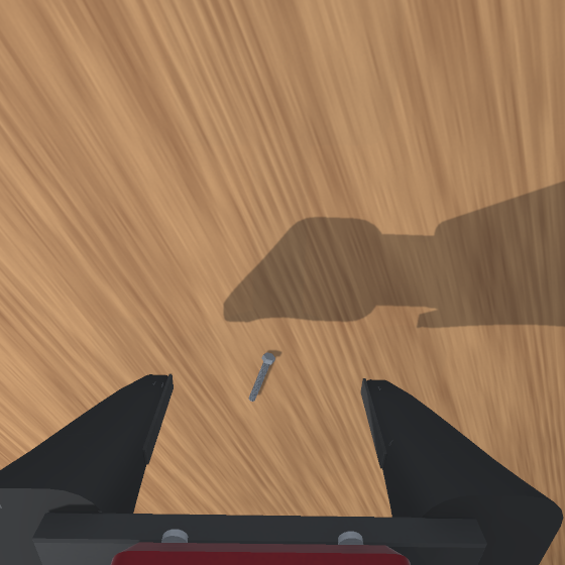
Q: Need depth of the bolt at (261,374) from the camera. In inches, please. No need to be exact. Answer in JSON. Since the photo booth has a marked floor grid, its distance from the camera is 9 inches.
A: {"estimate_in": 9}
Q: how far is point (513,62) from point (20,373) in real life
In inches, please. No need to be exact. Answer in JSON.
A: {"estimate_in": 11}
